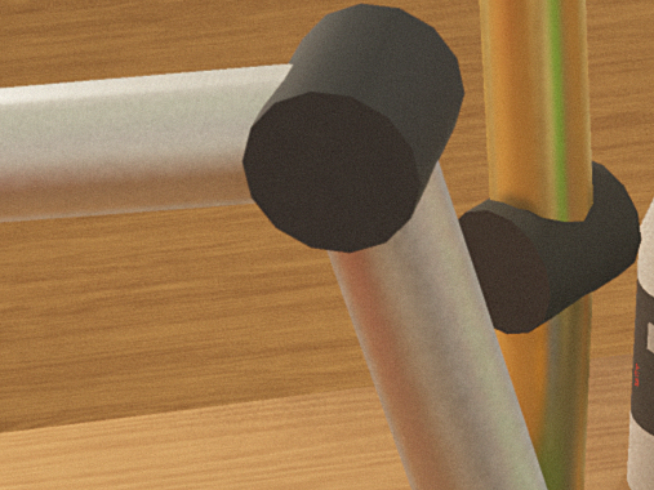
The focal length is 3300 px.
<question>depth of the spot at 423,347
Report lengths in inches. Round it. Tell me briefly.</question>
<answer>Maybe 41 inches.</answer>
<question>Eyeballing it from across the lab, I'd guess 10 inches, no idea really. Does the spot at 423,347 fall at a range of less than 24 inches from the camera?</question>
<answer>No.</answer>
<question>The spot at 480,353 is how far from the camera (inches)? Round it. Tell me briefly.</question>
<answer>Roughly 41 inches.</answer>
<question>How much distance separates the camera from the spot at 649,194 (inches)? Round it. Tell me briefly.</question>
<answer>It's roughly 124 inches from the lens.</answer>
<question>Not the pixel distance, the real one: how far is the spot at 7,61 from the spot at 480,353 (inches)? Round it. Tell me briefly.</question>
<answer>Roughly 94 inches in a straight line.</answer>
